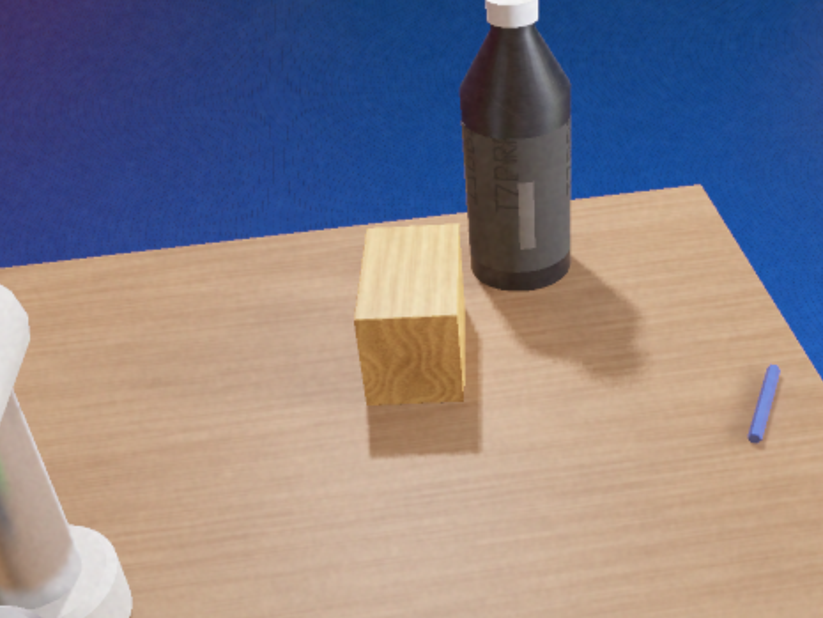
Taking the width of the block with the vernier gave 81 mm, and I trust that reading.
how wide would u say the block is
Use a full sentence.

The block has a width of 81 mm.

